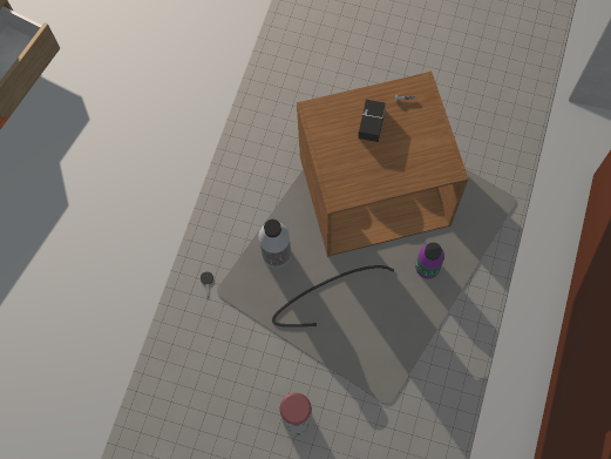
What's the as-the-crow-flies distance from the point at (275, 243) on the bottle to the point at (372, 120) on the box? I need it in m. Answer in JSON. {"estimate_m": 0.28}
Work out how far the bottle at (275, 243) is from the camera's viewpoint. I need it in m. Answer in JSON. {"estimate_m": 1.64}
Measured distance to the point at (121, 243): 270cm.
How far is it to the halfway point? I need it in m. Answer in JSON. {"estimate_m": 1.35}
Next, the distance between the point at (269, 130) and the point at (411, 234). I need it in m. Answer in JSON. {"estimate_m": 0.36}
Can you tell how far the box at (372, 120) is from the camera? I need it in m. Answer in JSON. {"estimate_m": 1.59}
